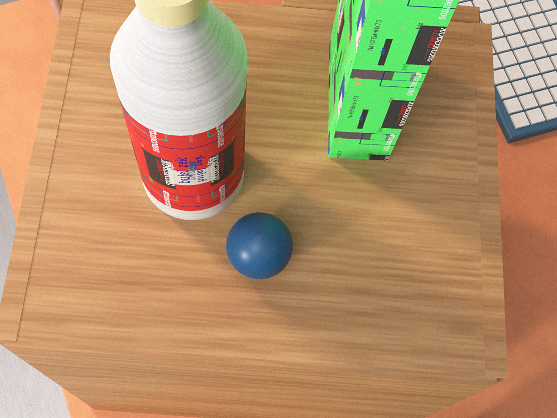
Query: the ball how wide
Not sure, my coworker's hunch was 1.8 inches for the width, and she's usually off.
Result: Approximately 1.5 inches.
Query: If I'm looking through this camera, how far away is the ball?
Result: Approximately 16.3 inches.
